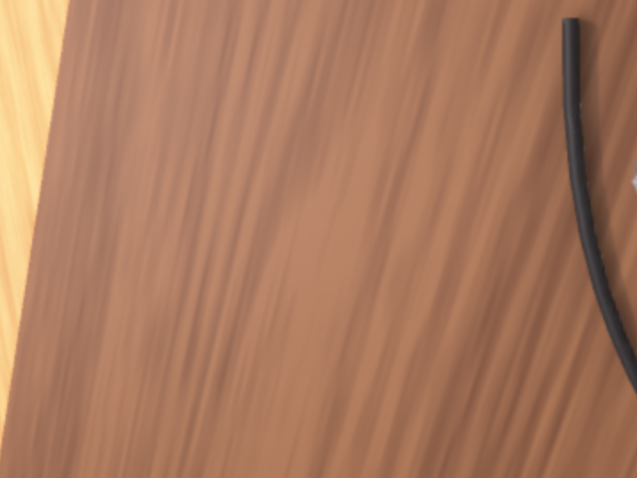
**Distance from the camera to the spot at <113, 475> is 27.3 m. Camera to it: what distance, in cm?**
27.3 m can't be right. It looks like about 27.3 centimeters.

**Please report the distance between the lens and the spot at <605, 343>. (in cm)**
20.3 centimeters

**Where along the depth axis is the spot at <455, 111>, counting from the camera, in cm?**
20.2 centimeters

